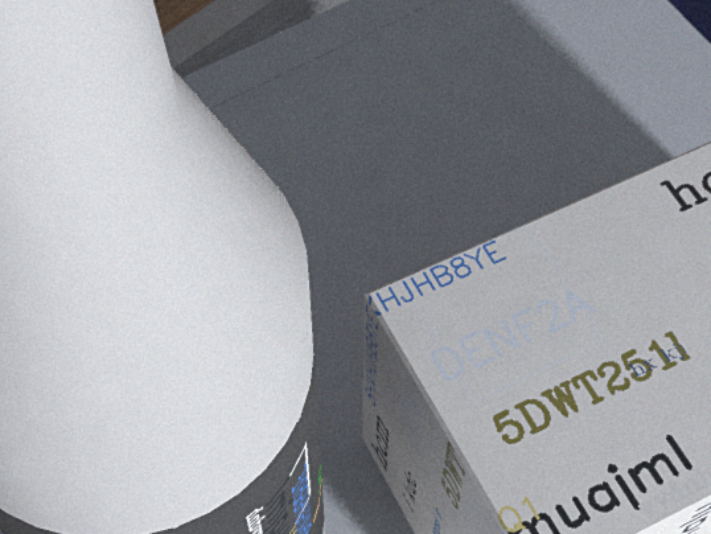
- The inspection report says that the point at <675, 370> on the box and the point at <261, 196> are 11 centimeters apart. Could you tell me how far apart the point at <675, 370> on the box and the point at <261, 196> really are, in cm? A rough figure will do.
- 11 centimeters
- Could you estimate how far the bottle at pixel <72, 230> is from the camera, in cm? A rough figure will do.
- 14 centimeters
